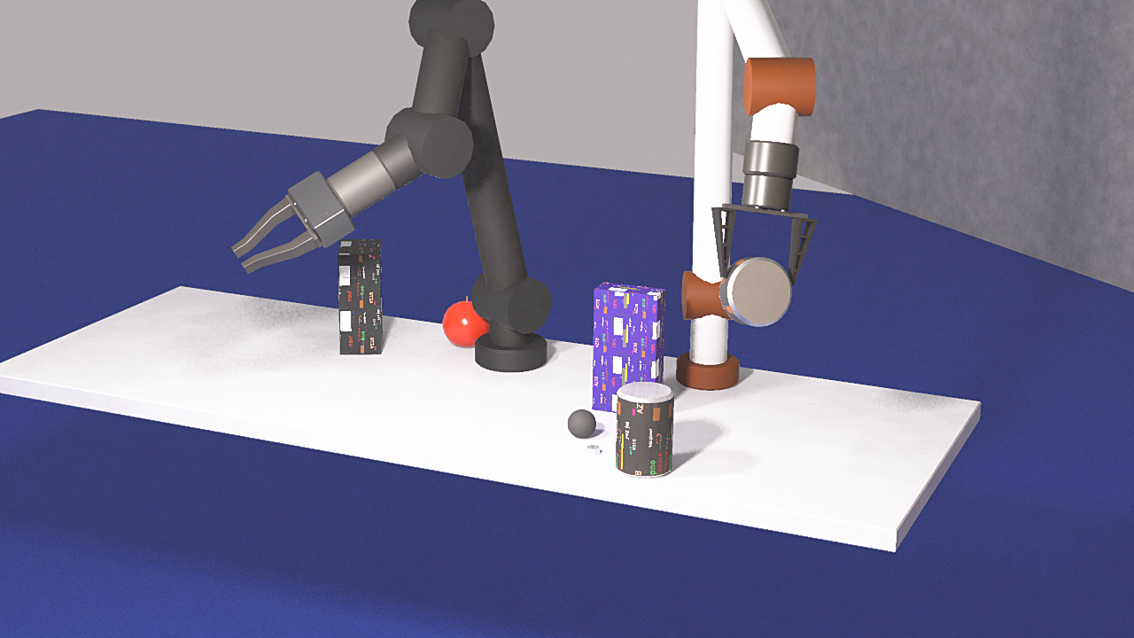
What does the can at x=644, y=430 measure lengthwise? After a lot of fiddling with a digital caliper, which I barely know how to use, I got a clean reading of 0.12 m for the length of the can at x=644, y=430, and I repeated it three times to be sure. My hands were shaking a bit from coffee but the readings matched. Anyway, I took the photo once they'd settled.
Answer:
0.12 m
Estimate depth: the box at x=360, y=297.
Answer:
approx. 2.76 m
